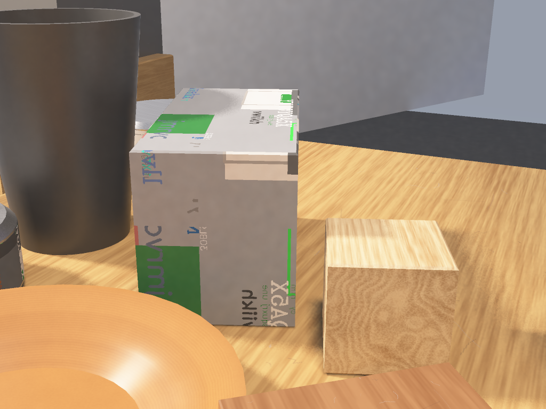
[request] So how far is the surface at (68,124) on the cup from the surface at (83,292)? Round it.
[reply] 4 inches
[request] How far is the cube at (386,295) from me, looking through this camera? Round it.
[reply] 9 inches
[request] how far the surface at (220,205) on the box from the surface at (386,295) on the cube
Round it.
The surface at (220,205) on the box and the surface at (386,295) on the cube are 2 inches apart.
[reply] 2 inches
